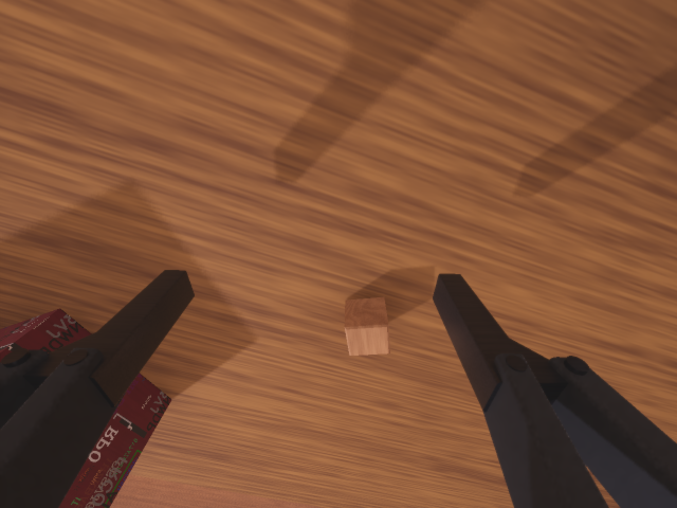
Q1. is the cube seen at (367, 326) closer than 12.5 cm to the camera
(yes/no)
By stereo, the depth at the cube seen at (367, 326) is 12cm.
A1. Yes.

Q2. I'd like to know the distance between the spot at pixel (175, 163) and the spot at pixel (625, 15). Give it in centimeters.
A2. I get 15.4 cm.

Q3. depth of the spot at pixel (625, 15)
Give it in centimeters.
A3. That's 7.7 cm.

